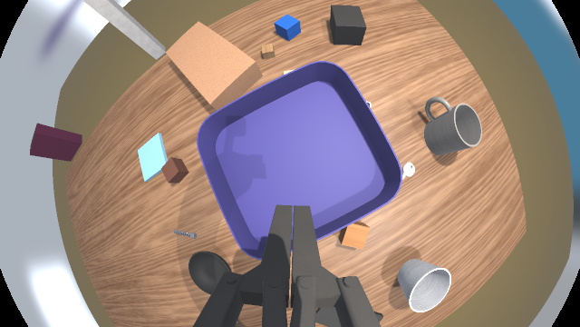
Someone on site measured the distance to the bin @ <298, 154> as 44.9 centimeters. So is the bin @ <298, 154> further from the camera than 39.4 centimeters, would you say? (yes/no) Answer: yes
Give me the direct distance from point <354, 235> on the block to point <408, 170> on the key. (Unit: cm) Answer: ~21.2 centimeters
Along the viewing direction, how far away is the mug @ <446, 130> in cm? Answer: ~32.1 centimeters
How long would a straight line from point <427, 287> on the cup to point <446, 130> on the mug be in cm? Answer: ~39 centimeters
